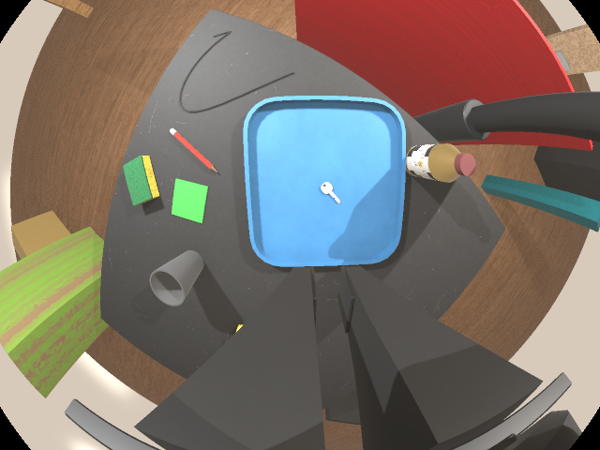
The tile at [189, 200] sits 38.2 cm from the camera.
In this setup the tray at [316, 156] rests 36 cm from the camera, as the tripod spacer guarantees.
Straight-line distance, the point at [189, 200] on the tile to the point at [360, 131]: 34.1 cm.
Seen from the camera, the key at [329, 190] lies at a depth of 37.3 cm.
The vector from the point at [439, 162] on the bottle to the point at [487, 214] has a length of 29.4 cm.
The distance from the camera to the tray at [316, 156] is 36 cm.
